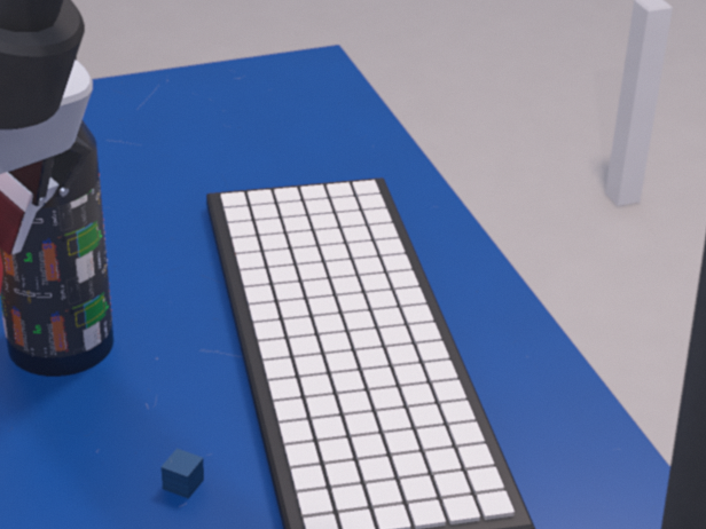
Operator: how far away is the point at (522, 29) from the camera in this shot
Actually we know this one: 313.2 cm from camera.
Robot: The depth is 313.2 cm.
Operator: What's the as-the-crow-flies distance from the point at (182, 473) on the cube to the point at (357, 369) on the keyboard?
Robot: I get 13.3 cm.
